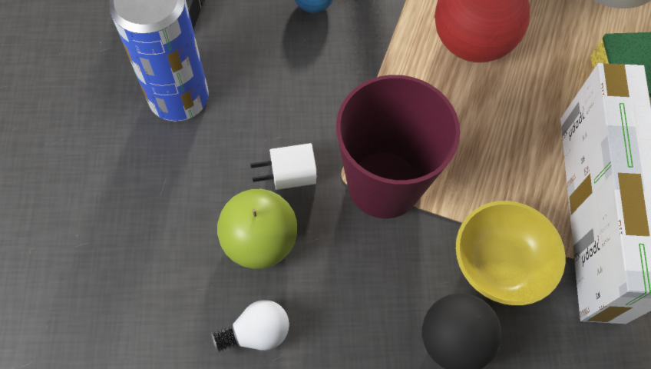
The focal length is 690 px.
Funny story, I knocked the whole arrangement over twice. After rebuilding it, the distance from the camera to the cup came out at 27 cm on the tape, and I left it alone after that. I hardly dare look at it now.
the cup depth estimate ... 27 cm
